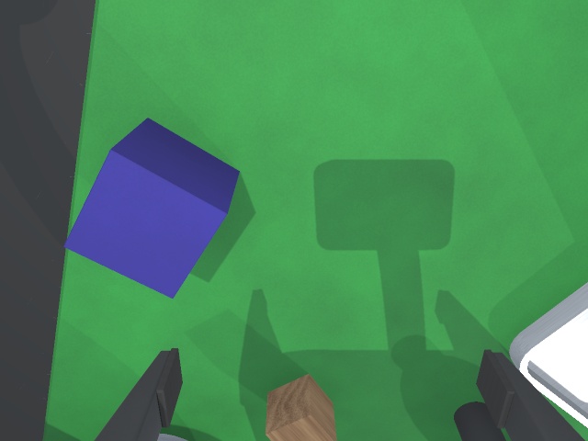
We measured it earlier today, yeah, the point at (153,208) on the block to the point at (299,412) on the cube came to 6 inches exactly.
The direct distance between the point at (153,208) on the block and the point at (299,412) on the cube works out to 6 inches.
